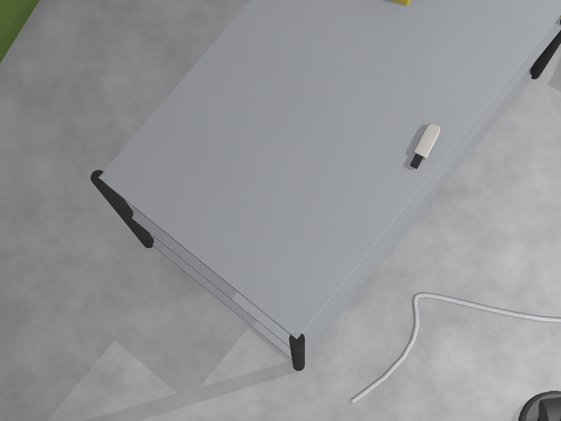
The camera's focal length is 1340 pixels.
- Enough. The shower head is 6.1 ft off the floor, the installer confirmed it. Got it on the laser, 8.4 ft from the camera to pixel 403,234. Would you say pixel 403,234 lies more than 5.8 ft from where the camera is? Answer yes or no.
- Yes
